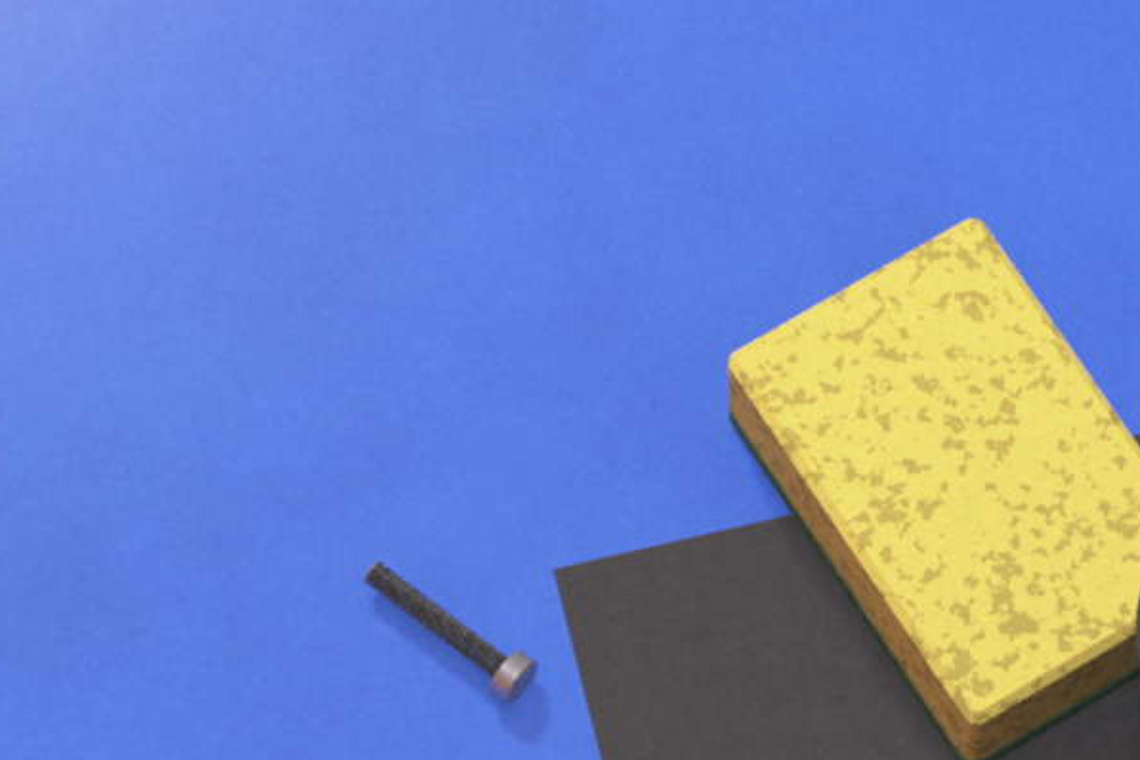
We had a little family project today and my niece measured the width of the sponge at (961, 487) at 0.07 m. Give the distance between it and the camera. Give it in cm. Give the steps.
Physical size ≈ 7.0 cm (from the question)
Edge pixels: (836, 581), (1106, 400)
Apparent size = √((1106 − 836)² + (581 − 400)²) = 325 px
Focal length ≈ 6600 px
Distance = focal length × physical size / apparent size = 6600 × 7.0 / 325 = 142.2 cm
